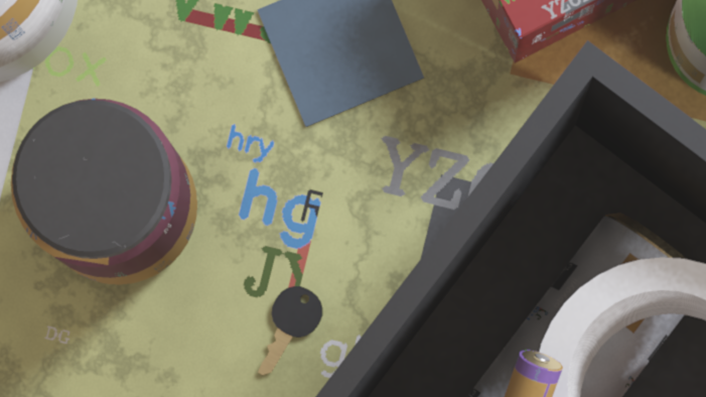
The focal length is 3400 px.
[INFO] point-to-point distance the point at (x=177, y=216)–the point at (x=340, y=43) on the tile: 0.5 ft
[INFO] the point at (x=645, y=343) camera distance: 4.8 ft
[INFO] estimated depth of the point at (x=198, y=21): 5 ft
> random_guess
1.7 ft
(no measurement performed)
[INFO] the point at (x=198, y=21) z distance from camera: 5 ft
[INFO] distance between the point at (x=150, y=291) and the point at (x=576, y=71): 0.9 ft
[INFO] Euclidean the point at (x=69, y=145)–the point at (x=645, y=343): 0.9 ft
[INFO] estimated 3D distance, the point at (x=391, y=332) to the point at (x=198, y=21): 0.8 ft
